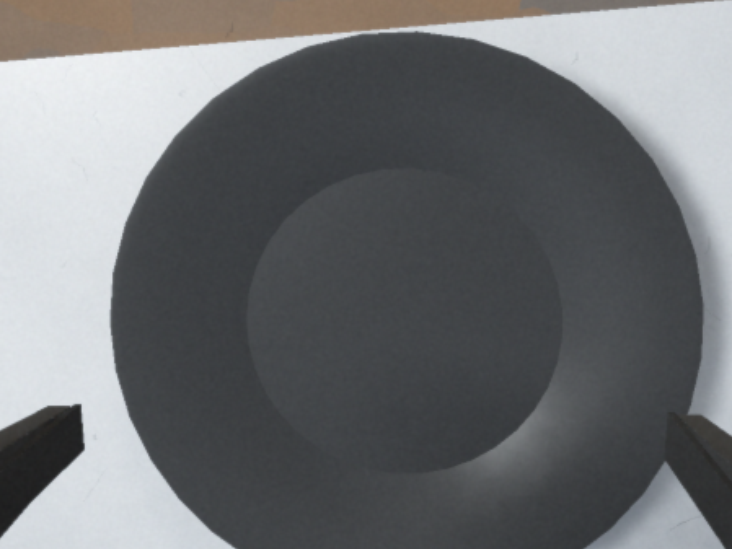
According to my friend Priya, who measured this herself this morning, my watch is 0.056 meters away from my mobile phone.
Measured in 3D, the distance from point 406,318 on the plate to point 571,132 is 0.069 meters.
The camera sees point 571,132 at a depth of 0.209 meters.
